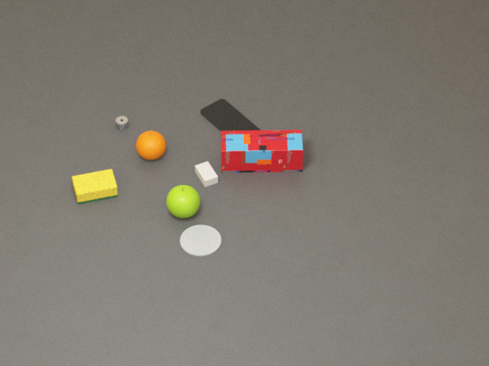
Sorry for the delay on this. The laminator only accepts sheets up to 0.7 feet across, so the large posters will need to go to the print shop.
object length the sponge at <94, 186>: 0.3 feet
